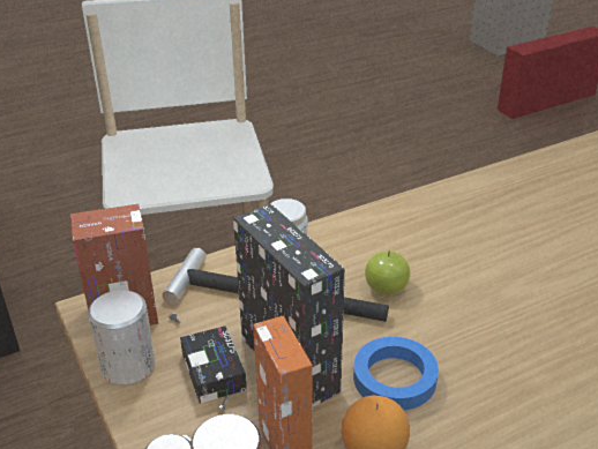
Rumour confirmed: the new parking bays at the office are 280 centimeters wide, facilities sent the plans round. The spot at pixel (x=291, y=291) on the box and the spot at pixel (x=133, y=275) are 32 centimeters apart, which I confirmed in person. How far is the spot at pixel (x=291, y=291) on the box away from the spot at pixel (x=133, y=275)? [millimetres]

320 millimeters.

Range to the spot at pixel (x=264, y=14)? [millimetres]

5009 millimeters.

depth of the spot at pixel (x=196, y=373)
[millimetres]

1174 millimeters.

